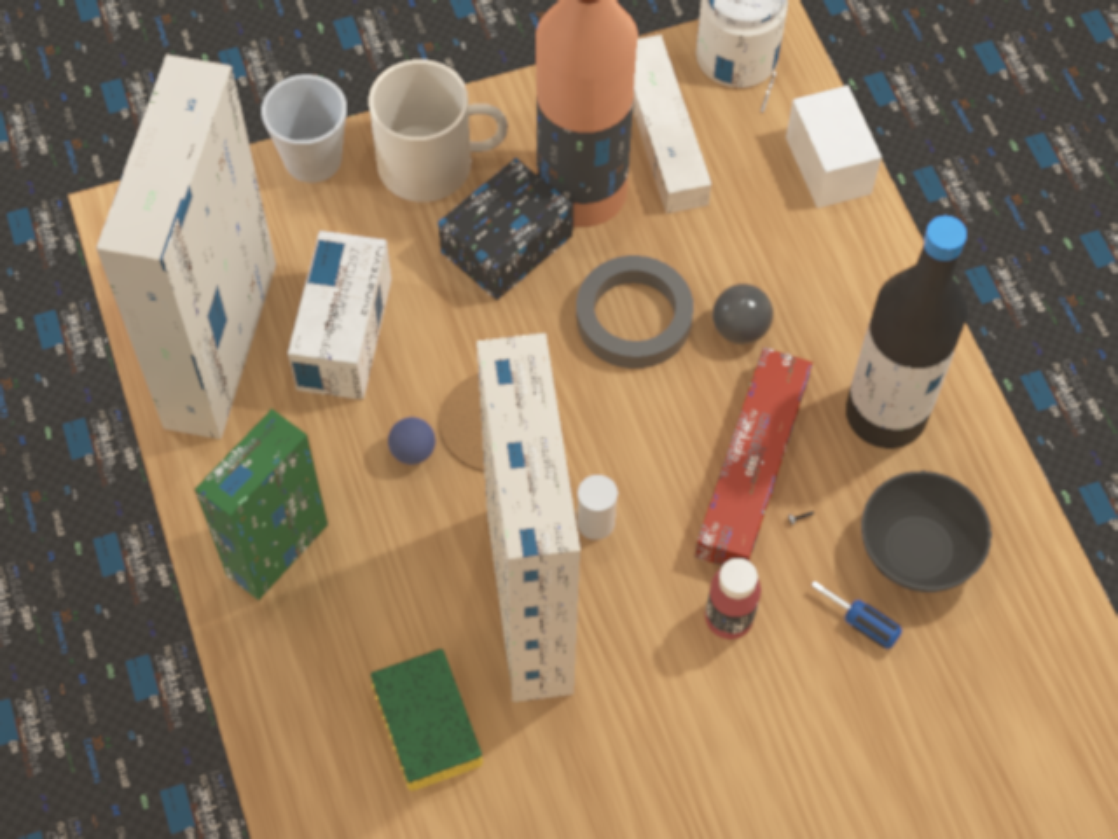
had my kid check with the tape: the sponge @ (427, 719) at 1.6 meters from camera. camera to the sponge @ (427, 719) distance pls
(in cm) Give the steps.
Distance from the camera = 160.0 cm (as stated)
There's nothing to calculate: the depth is 160.0 cm.
